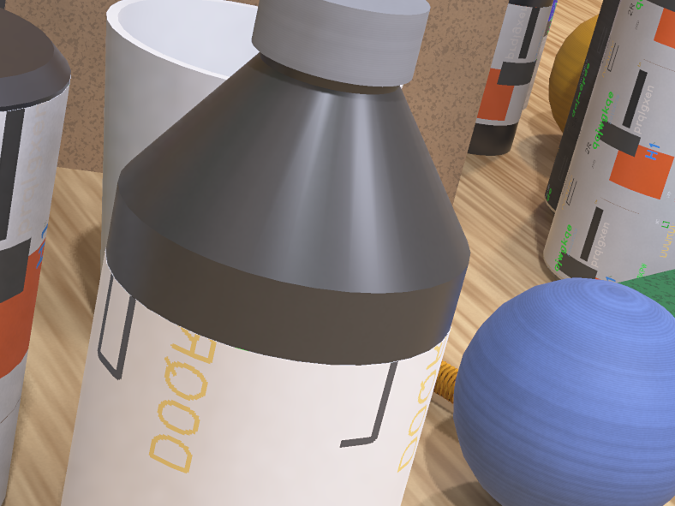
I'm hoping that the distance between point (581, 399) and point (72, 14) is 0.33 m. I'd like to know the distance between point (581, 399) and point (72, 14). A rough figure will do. 0.26 m
